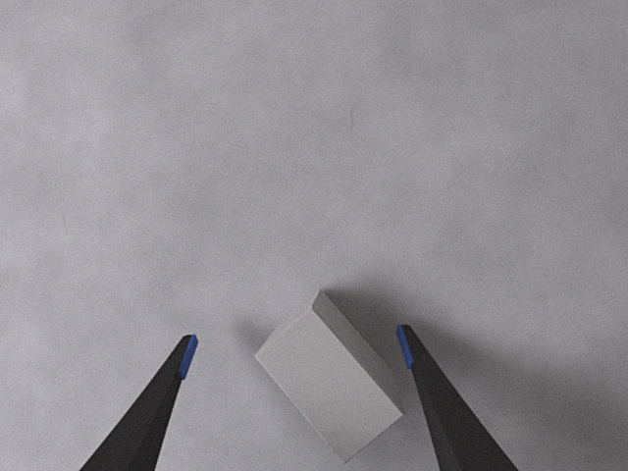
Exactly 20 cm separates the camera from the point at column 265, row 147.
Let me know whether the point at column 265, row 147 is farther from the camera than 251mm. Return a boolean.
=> False
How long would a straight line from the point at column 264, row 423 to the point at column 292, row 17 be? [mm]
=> ~279mm.
